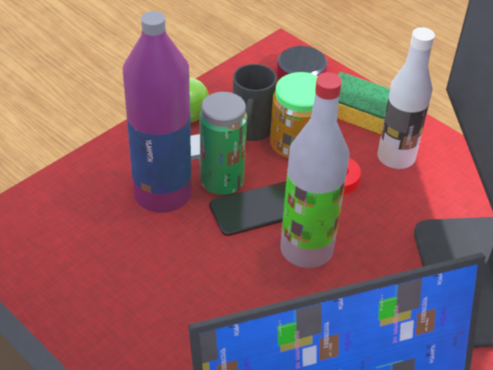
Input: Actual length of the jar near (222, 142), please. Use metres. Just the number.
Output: 0.16
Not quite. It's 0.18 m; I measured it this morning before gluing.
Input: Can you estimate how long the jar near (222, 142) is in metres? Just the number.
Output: 0.18
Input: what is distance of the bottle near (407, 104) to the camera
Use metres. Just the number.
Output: 1.43
